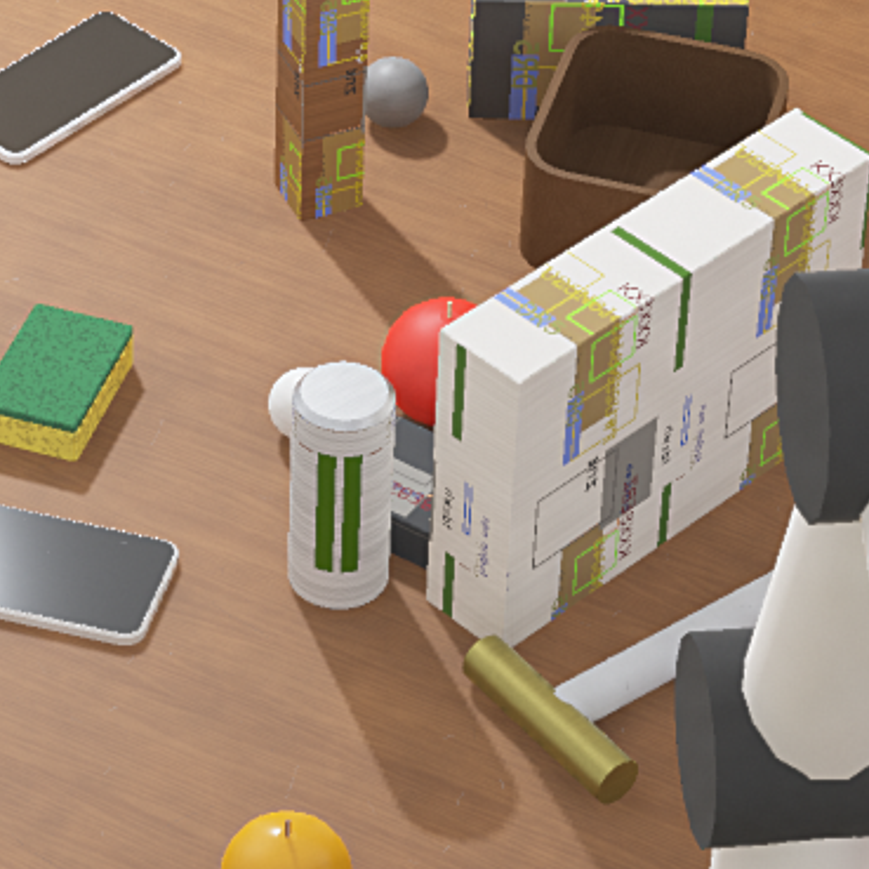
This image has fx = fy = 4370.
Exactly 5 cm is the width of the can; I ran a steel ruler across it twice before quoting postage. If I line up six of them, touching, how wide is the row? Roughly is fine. Going by the figure you gave, it's 30 cm.
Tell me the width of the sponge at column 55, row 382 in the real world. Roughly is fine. 6 cm wide.
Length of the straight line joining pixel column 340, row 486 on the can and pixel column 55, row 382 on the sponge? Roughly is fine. I get 22 cm.
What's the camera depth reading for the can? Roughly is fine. That's 220 cm.
